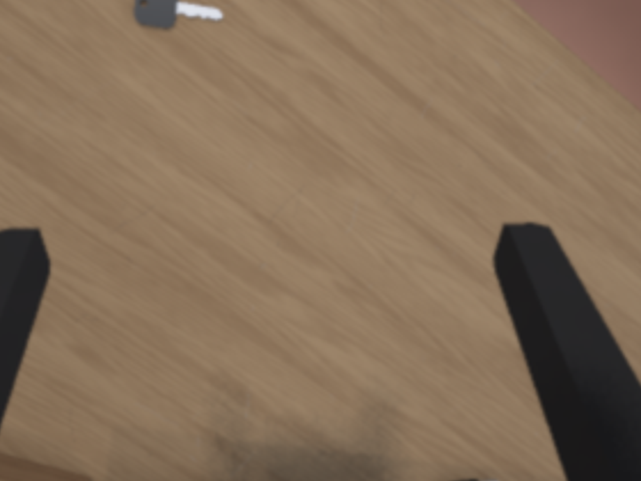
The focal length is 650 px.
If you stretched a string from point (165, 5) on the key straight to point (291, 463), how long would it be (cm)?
27.9 cm
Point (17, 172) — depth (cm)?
34.3 cm
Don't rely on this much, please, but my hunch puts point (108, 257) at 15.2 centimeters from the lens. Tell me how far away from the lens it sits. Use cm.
36.3 cm
